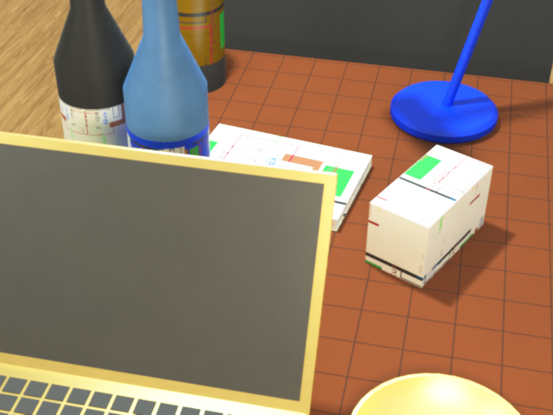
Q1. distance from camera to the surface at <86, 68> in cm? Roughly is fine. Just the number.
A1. 86

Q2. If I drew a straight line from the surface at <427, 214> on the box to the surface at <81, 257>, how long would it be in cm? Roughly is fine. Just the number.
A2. 32

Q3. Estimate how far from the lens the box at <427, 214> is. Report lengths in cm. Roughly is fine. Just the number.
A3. 89

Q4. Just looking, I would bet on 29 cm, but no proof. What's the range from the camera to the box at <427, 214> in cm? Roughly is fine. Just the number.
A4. 89

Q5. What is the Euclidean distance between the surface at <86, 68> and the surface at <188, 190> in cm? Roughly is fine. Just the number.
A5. 18

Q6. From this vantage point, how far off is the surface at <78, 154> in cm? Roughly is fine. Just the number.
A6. 78

